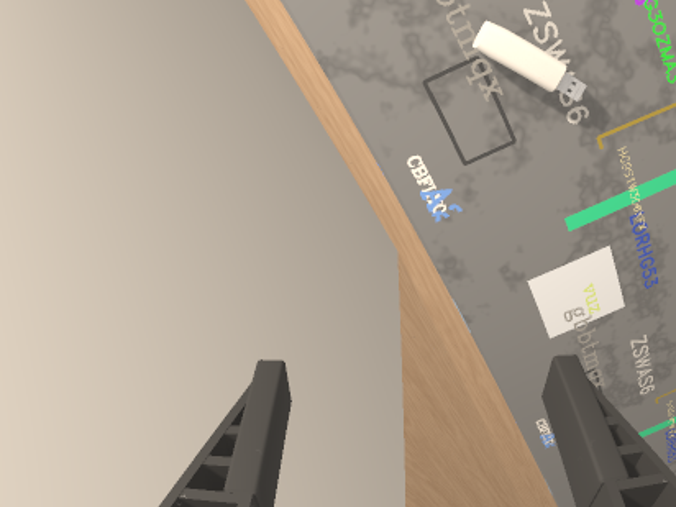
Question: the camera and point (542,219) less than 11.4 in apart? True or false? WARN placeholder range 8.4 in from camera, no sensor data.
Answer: true

